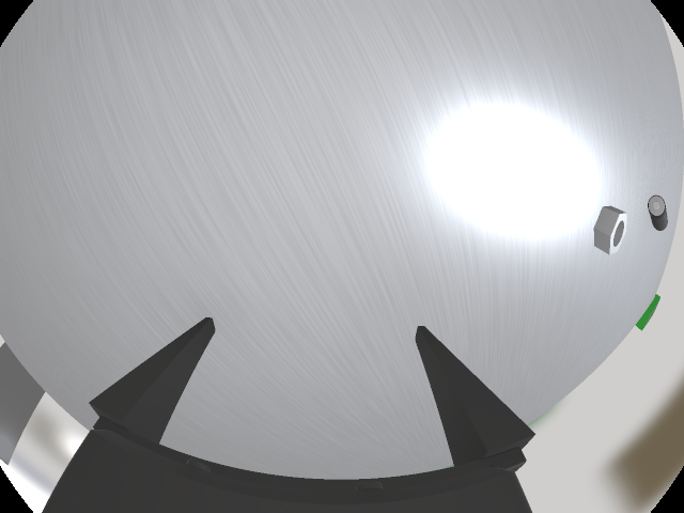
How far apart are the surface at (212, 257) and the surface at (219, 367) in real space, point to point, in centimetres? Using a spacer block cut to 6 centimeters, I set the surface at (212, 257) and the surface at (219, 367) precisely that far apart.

6 centimetres

